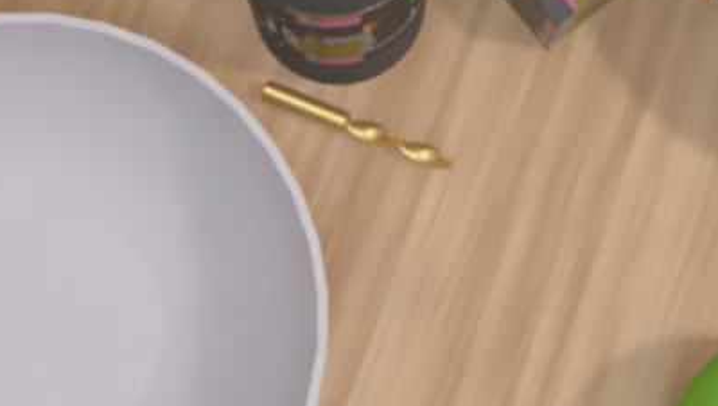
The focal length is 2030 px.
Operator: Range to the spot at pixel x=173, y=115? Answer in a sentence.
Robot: The depth is 0.662 meters.
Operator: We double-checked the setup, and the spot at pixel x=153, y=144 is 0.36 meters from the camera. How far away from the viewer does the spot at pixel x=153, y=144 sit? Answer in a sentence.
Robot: That's 0.36 meters.
